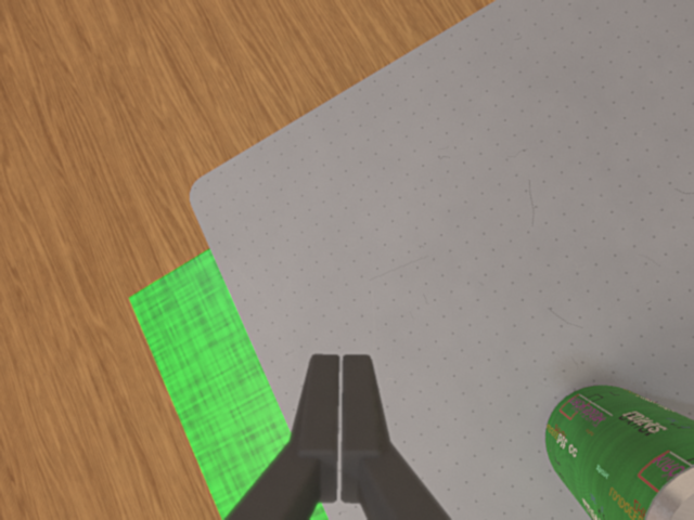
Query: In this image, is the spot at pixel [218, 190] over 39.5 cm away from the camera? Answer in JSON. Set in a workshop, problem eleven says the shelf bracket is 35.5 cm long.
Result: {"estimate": false}
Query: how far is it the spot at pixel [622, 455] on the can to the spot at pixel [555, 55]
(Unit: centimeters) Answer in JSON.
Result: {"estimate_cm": 25.4}
